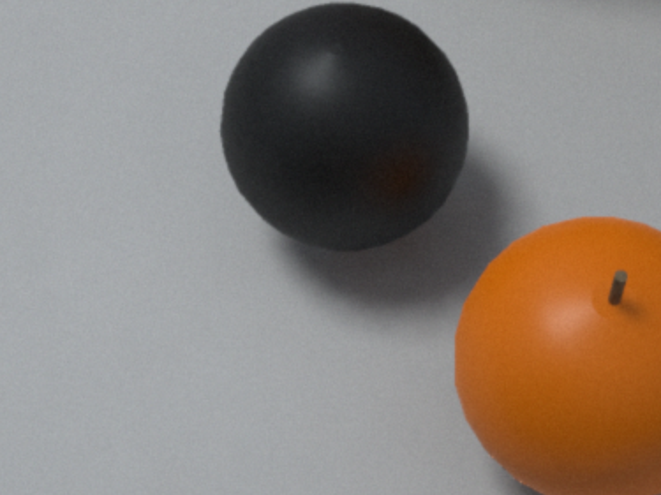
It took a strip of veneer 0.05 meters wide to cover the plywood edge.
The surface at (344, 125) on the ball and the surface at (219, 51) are 0.094 meters apart.
